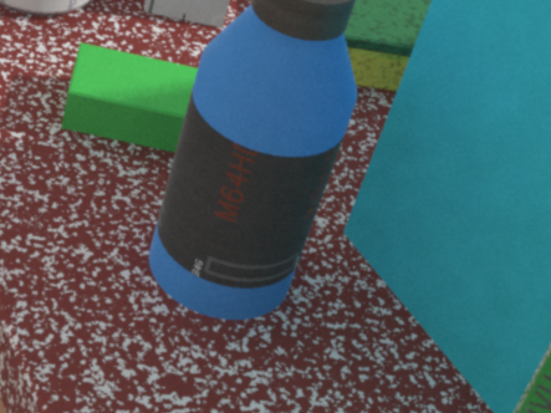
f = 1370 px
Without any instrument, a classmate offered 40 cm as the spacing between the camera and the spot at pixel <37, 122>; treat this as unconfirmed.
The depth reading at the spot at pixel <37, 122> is 51.6 cm.
